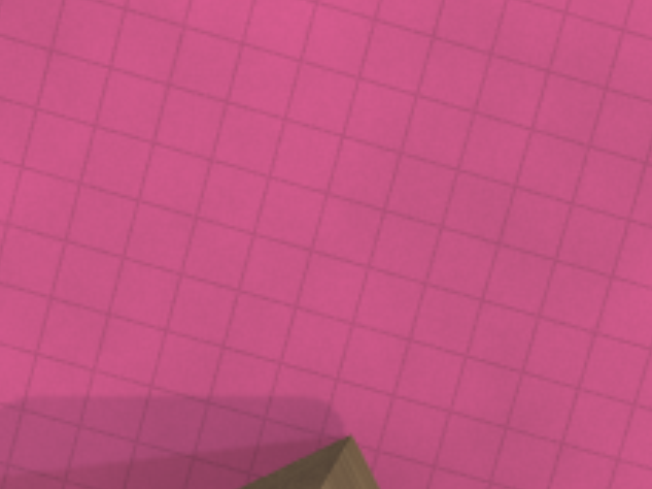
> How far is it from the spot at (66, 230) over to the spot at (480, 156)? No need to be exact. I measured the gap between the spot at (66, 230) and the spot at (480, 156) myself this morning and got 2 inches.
2 inches
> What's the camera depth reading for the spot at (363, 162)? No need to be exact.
7 inches
